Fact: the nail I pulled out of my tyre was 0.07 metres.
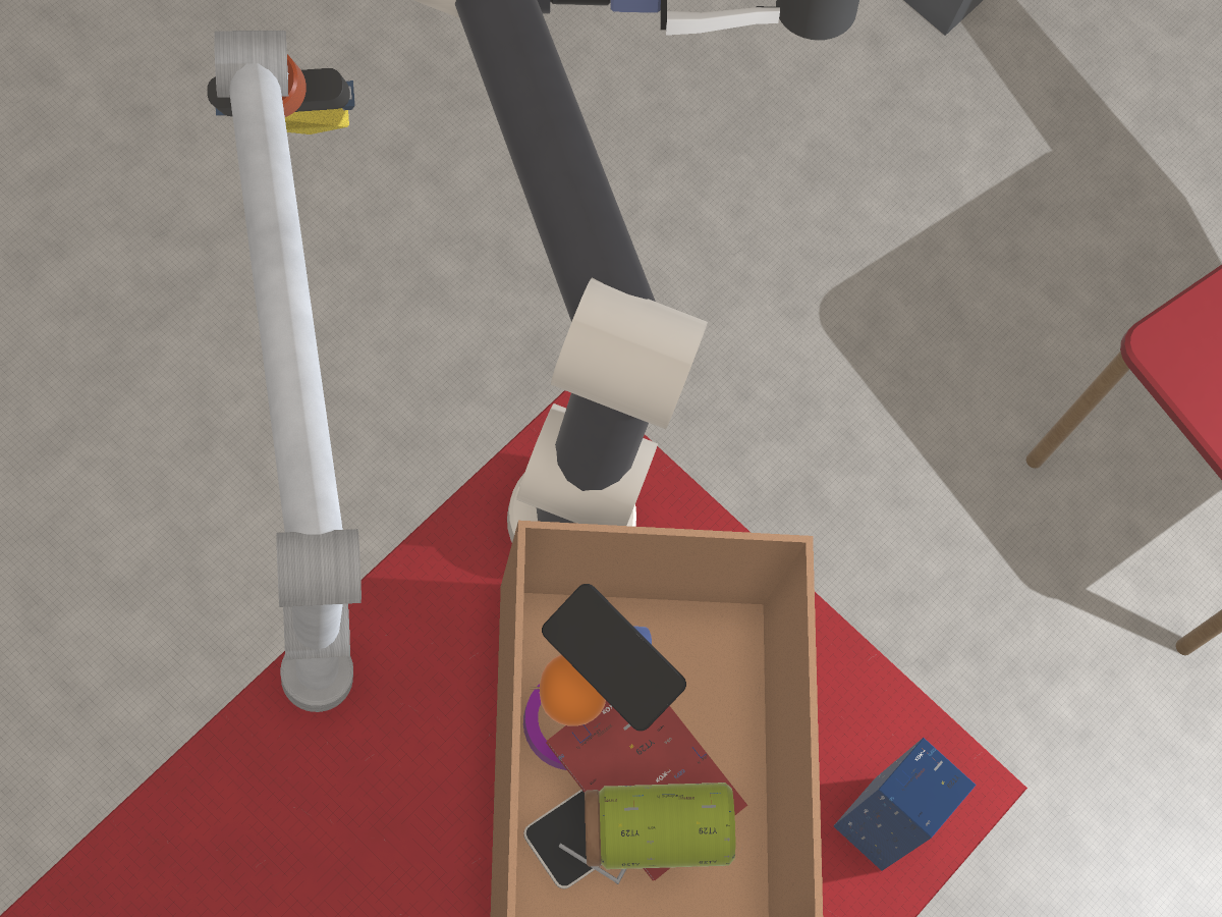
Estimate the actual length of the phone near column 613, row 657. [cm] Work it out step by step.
Distance: about 205.7 cm
Edge pixels: (562, 605), (665, 709)
Apparent size = sqrt((665 - 562)^2 + (709 - 605)^2) = 146 px
Focal length: about 2040 px
Actual size = distance * apparent size / focal length = 205.7 * 146 / 2040 = 14.7 cm
